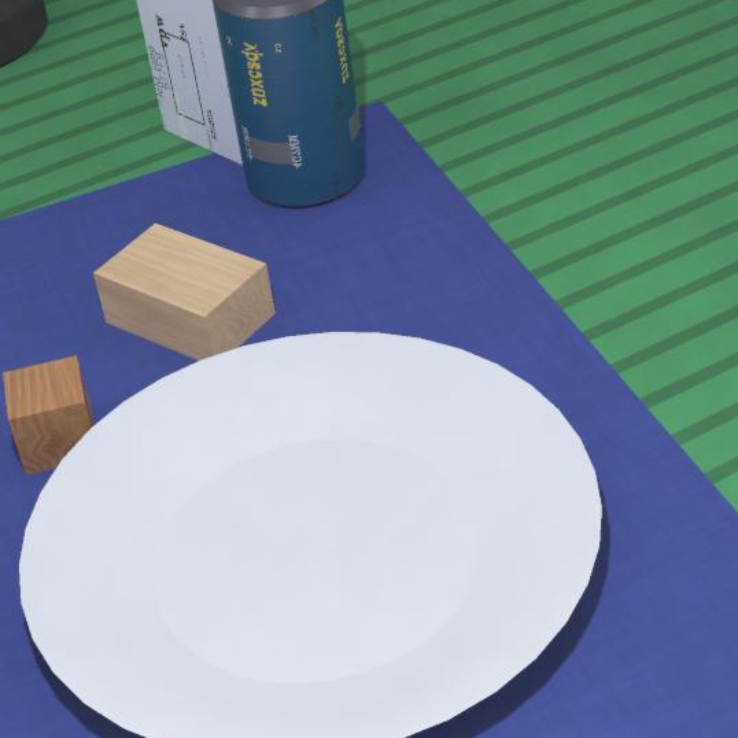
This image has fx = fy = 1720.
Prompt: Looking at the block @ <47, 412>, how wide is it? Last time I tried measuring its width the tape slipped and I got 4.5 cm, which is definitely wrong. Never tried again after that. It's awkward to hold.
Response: About 3.6 cm

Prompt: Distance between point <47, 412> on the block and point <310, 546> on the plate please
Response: About 13.6 cm

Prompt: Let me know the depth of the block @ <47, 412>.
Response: About 75.9 cm

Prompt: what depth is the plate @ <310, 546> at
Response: About 72.1 cm

